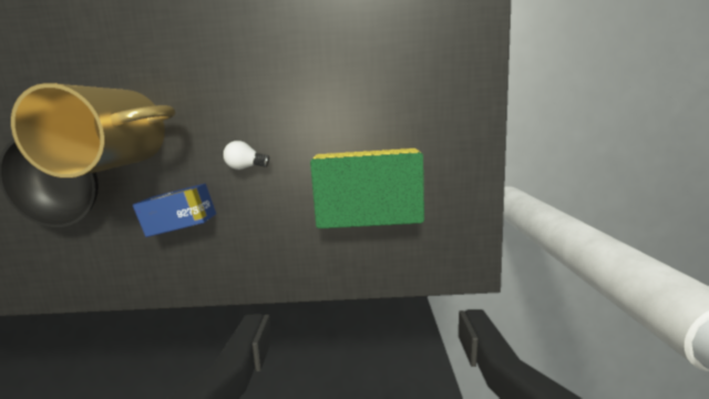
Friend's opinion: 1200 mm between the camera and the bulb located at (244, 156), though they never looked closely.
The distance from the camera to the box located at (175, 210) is 379 mm.
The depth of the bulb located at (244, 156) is 373 mm.
